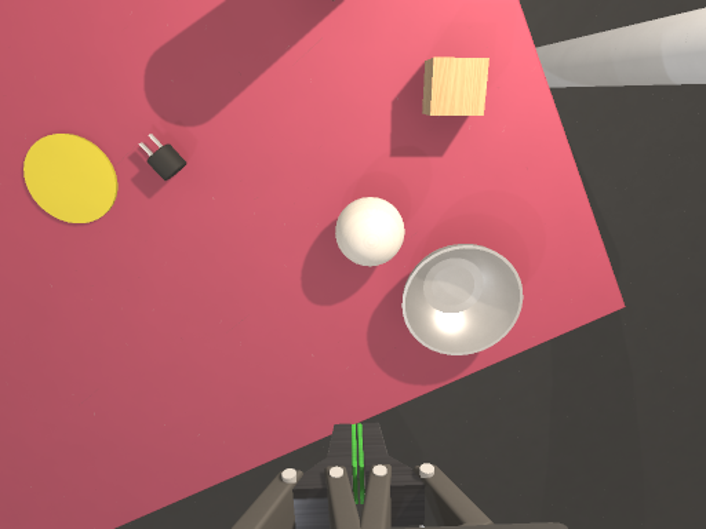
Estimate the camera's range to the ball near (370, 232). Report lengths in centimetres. 42 cm.
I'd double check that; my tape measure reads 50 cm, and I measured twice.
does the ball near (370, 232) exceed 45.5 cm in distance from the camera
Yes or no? Yes.
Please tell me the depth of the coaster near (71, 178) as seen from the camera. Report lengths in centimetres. 54.9 cm.
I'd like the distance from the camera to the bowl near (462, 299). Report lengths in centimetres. 61 cm.
